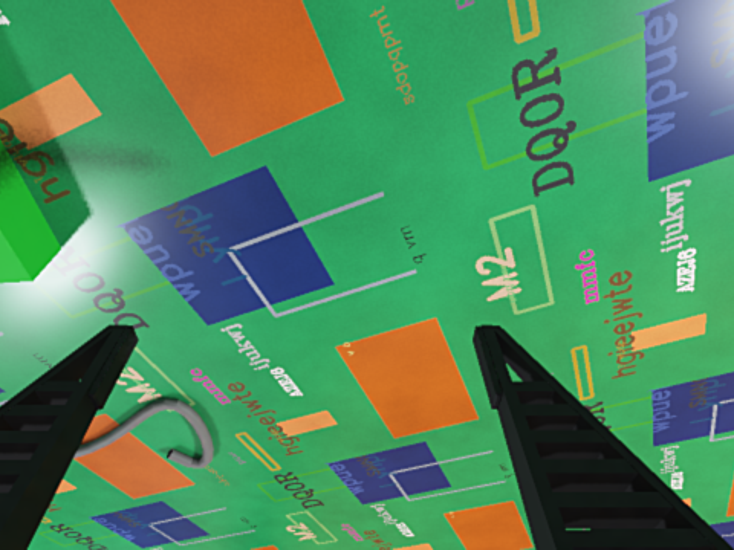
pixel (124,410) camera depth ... 222 mm
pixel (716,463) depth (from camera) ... 262 mm
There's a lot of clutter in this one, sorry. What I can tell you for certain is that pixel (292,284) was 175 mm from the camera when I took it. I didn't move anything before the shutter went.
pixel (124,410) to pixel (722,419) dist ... 301 mm
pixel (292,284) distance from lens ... 175 mm
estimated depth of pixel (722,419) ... 235 mm
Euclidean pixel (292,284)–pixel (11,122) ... 101 mm
